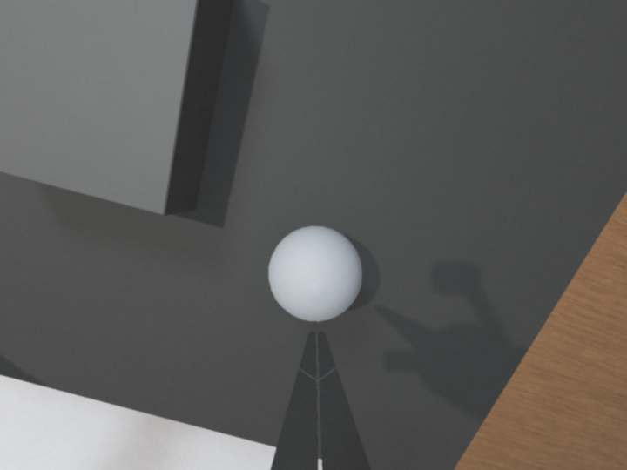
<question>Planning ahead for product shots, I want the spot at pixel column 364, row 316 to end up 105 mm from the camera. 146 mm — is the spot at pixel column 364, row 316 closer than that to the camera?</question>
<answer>no</answer>
